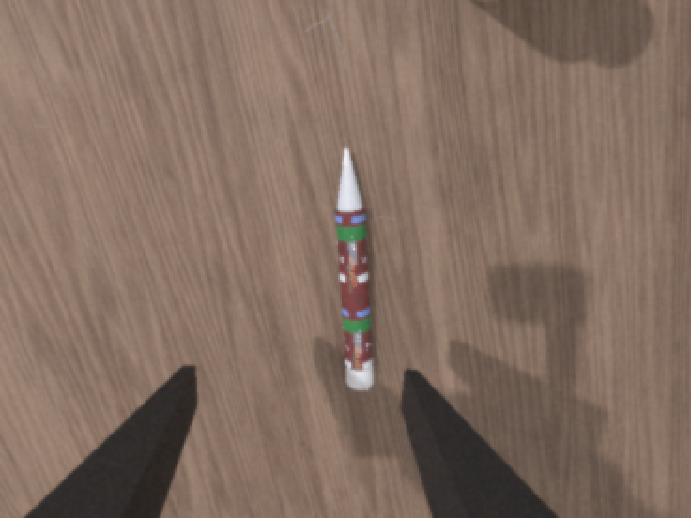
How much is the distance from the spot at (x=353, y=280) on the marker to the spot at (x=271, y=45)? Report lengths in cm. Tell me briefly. My estimate is 12.2 centimeters.
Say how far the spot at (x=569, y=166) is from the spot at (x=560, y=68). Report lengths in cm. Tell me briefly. It's about 4.9 centimeters.
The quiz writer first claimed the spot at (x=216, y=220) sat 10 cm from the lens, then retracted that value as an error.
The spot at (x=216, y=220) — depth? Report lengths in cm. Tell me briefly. Its depth is about 22.1 centimeters.
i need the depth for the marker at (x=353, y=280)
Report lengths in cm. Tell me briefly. Somewhere near 22.2 centimeters.
